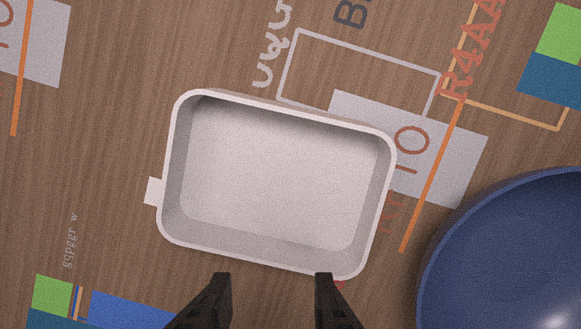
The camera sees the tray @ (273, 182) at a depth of 0.289 m.
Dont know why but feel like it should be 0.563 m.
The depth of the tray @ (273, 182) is 0.289 m.
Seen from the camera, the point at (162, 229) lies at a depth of 0.258 m.
